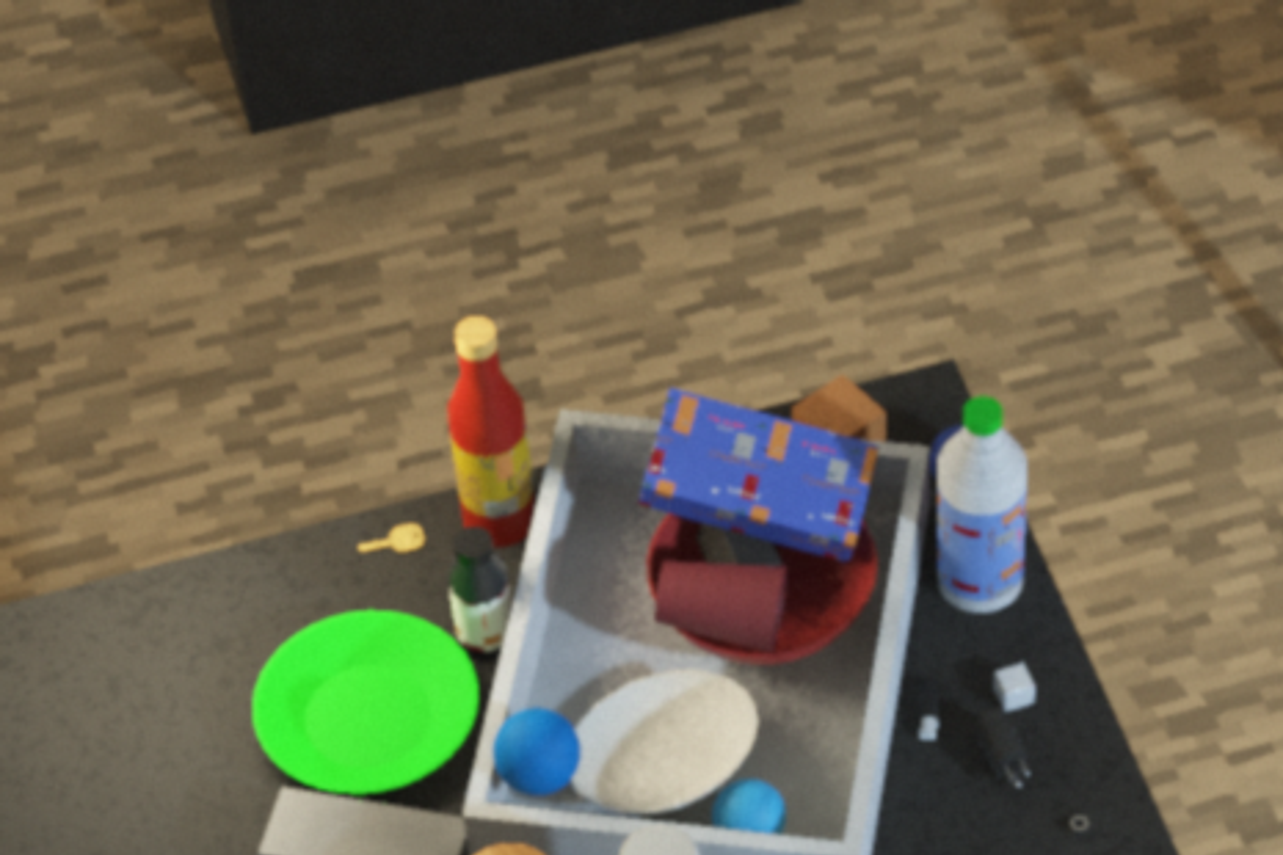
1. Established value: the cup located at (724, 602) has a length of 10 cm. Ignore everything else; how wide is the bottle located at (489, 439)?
6 cm wide.
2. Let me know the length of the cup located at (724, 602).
No need to estimate: it's 10 cm.
